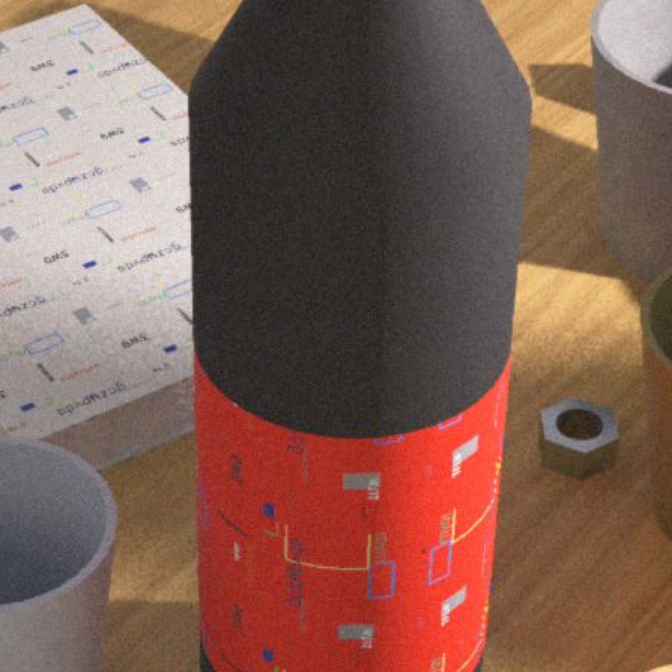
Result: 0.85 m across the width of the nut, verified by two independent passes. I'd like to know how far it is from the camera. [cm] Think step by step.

0.85 m can't be right, so I'll go by the picture.
Physical span ≈ 2.8 cm
Opposite edges: (538, 438), (618, 438)
Span in the image = 618 - 538 = 80 px
Focal length ≈ 2410 px
Depth = focal length · physical span / span in the image = 2410 · 2.8 / 80 = 84.3 cm
